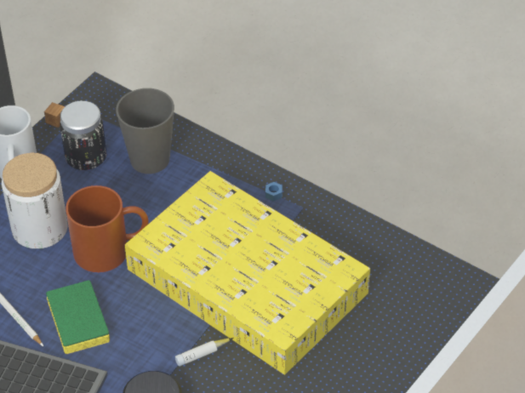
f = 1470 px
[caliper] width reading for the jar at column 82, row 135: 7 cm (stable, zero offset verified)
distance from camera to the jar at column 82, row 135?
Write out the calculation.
True size = 7.0 cm (your figure)
Edge pixels: (62, 138), (104, 132)
Size in the image = √((104 - 62)² + (138 - 132)²) = 42 px
Distance = focal length · true size / size in the image = 1470 · 7.0 / 42 = 245.0 cm
